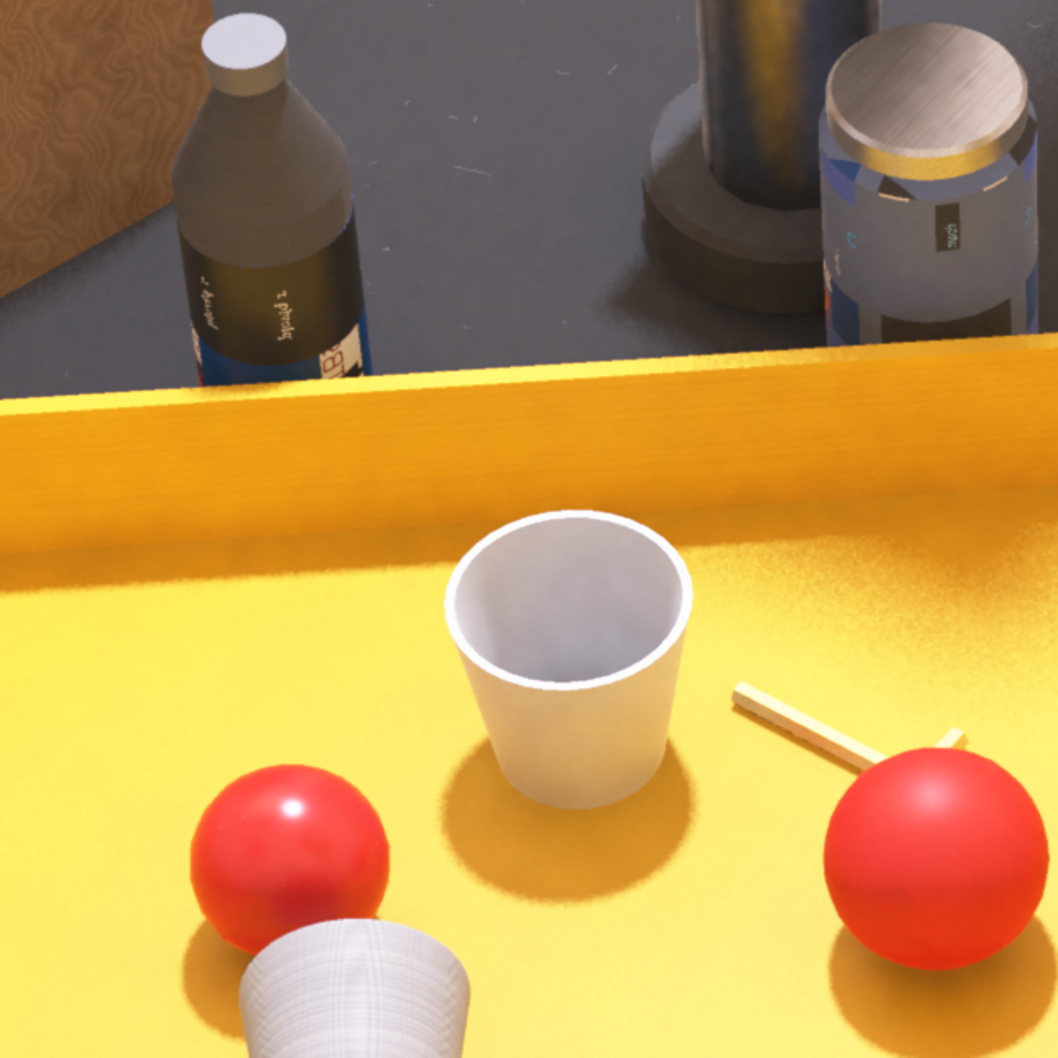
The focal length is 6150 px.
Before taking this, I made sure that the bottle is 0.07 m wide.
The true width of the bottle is 0.07 m.
